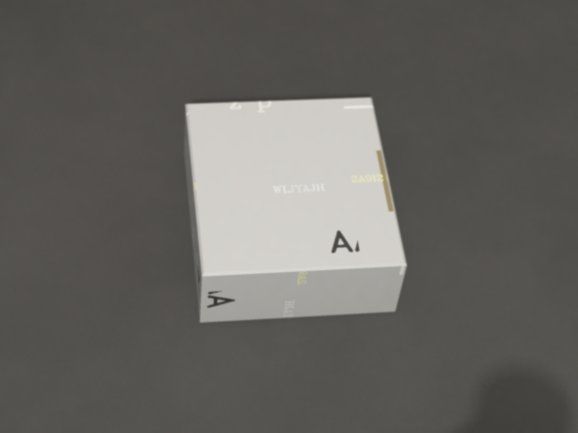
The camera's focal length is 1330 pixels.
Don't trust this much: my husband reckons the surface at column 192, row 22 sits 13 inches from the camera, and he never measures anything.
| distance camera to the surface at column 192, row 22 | 22 inches |
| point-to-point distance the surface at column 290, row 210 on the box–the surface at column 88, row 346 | 3.3 inches |
